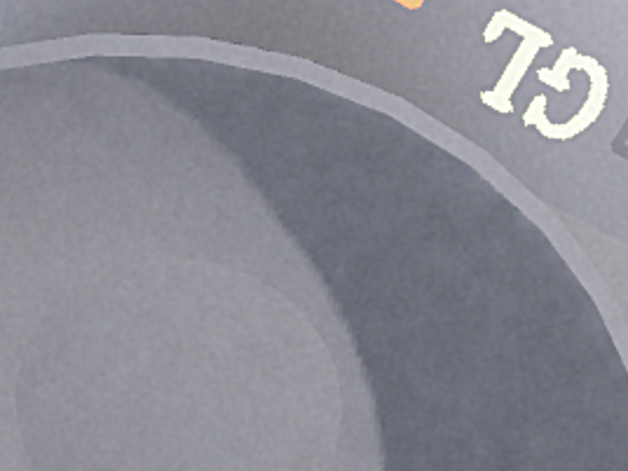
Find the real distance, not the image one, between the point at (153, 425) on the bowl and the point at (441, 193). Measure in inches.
3 inches.

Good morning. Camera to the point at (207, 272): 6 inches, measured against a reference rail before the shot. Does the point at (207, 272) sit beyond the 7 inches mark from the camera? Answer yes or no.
No.

